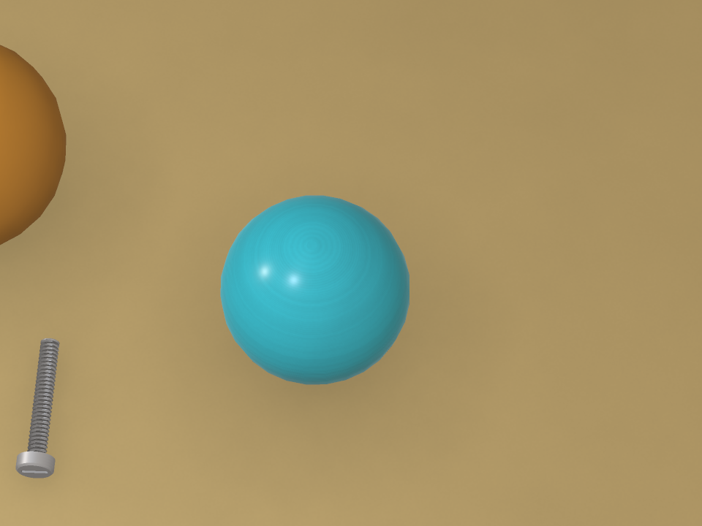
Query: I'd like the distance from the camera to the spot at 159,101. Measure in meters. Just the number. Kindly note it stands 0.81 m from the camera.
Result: 0.81
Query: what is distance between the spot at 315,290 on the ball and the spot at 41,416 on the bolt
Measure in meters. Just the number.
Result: 0.11
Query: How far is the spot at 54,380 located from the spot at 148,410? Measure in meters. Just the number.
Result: 0.034
